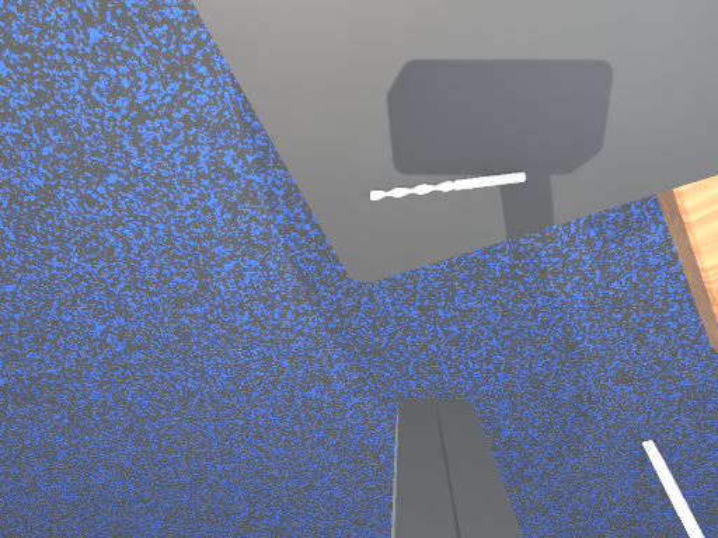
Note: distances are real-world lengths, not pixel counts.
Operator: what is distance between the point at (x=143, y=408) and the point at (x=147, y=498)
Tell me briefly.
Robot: ~28.4 inches
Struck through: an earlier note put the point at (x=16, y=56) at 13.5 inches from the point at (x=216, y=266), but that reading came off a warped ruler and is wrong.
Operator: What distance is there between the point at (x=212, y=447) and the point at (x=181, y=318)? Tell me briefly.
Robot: Estimated: 27.9 inches.
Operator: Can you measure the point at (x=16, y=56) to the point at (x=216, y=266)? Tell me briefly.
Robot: ~22.7 inches
